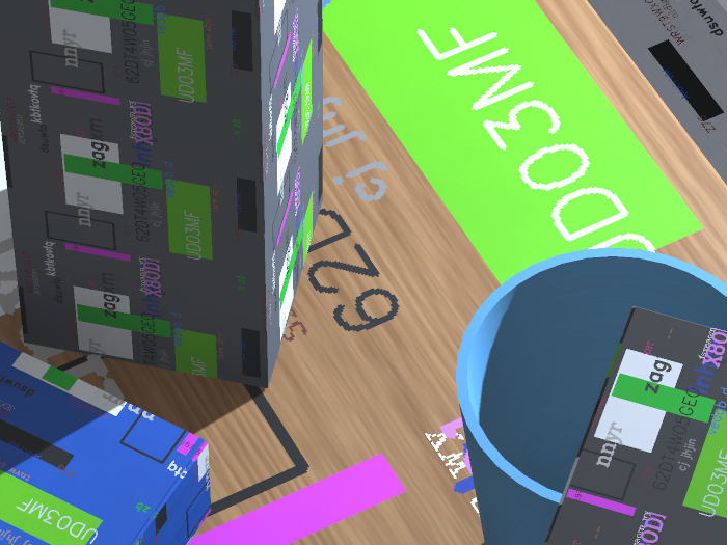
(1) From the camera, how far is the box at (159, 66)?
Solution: About 1048 mm
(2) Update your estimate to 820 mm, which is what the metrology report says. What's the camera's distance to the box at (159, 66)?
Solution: 820 mm
